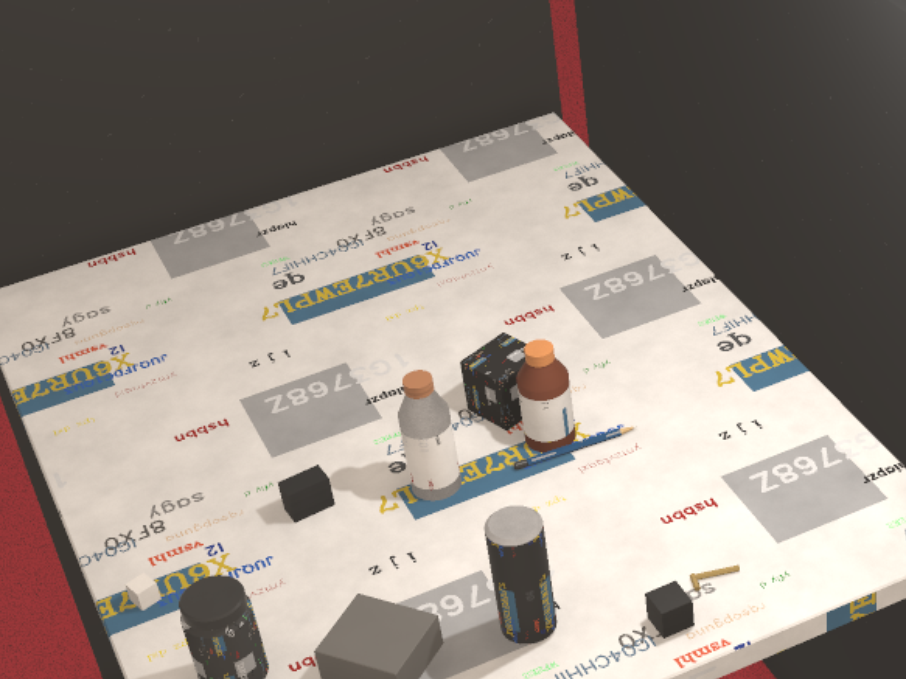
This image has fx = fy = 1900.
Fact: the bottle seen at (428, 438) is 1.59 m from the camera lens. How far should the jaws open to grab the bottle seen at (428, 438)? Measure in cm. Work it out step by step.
Depth ≈ 159.0 cm, as given
Endpoints: (403, 439), (452, 430)
Size in the image = √((452 − 403)² + (439 − 430)²) = 50 px
True size = depth × size in the image ÷ focal length = 159.0 × 50 ÷ 1900 = 4.2 cm
